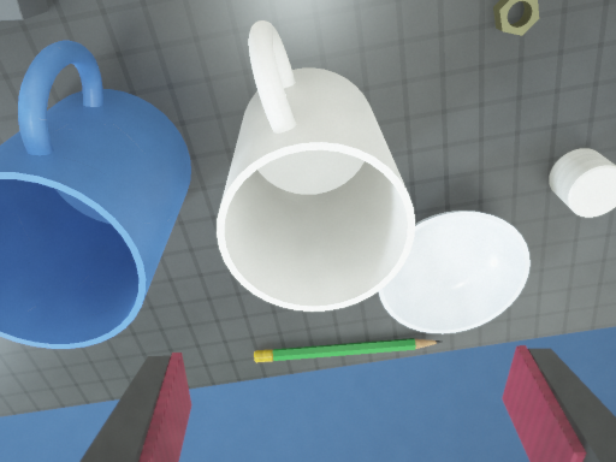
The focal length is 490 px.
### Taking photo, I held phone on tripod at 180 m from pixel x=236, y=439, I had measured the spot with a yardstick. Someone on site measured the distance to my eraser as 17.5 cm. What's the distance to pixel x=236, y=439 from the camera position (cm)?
180 m can't be right. It looks like about 182.2 cm.

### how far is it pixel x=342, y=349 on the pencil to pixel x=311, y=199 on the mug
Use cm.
13.6 cm

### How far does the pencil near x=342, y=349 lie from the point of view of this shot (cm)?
38.3 cm

